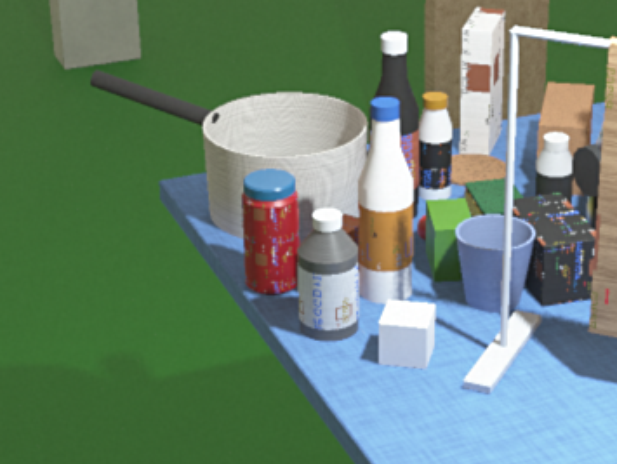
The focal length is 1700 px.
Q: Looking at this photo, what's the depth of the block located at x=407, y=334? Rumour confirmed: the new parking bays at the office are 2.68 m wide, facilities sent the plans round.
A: 1.77 m
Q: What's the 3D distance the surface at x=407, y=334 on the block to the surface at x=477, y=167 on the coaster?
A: 0.51 m
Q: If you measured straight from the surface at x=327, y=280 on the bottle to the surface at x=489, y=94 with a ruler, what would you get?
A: 0.52 m
